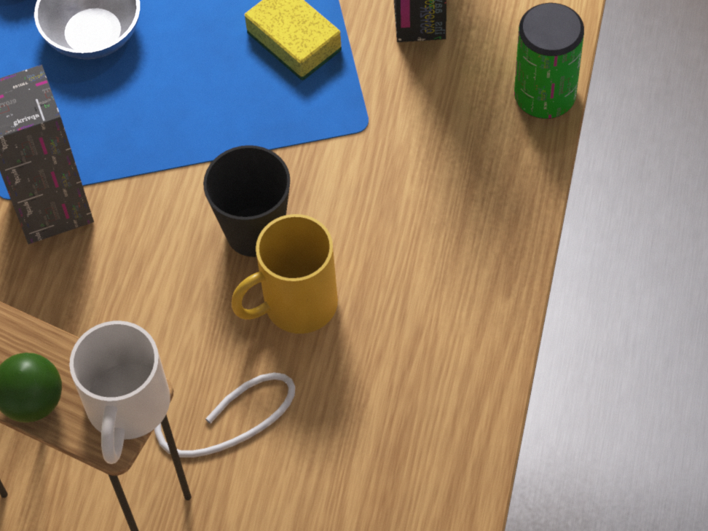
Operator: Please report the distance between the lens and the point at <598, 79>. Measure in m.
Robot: 2.94 m
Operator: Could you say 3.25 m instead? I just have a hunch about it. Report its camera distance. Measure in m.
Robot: 2.94 m
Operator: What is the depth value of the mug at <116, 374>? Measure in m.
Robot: 1.51 m
